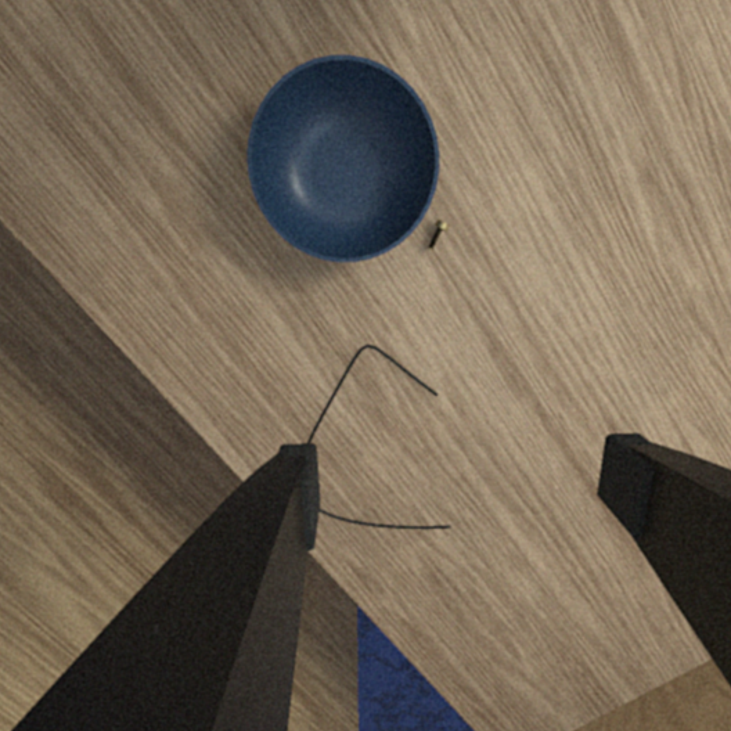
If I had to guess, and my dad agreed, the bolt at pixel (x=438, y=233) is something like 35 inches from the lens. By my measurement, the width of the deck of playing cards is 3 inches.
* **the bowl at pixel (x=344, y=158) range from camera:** 14 inches
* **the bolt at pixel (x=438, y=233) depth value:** 14 inches
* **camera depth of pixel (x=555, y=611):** 20 inches
